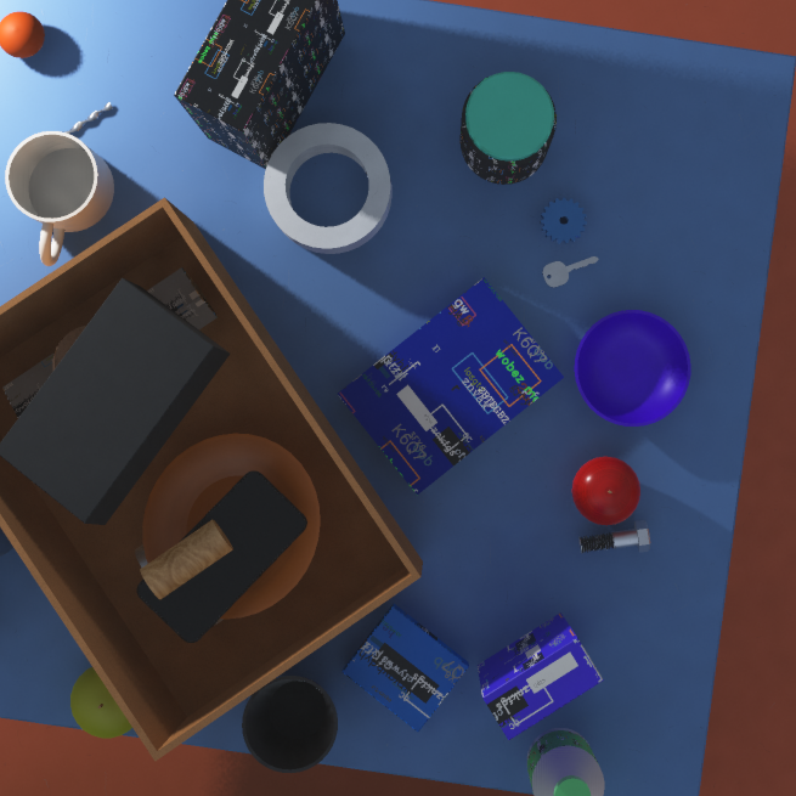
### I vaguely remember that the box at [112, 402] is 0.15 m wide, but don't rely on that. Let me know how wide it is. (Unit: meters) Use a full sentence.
The width across the box at [112, 402] works out to 0.11 m.

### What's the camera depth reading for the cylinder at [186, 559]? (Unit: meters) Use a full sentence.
Relative to the camera, the cylinder at [186, 559] sits at a depth of 1.43 m.

